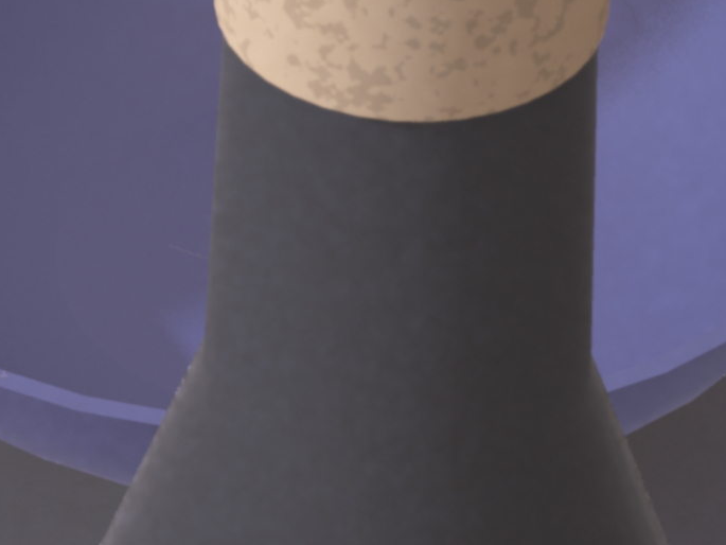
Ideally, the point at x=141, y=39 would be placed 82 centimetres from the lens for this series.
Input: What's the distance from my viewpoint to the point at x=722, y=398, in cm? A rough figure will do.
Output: 58
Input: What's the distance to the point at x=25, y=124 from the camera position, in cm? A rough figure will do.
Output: 61
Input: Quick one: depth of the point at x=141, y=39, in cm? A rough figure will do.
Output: 63
